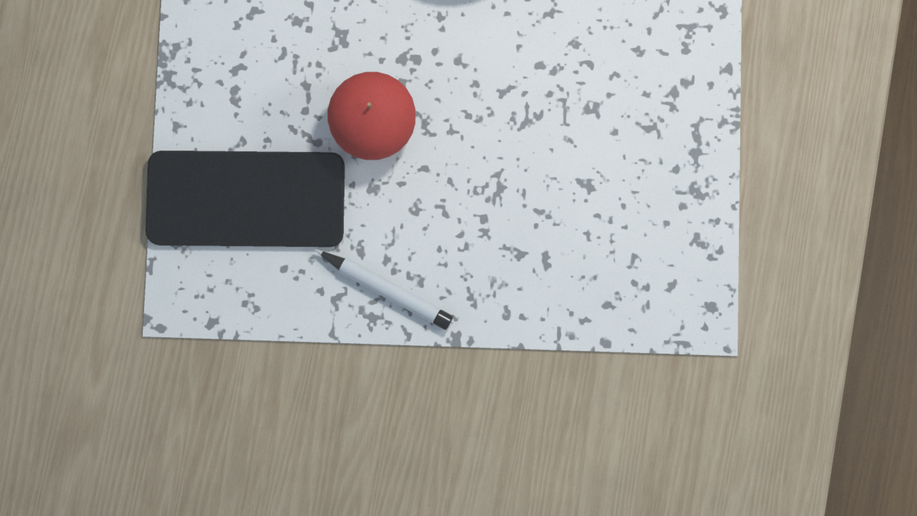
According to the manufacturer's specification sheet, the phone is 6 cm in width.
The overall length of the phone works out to 12 cm.
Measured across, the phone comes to 6 cm.
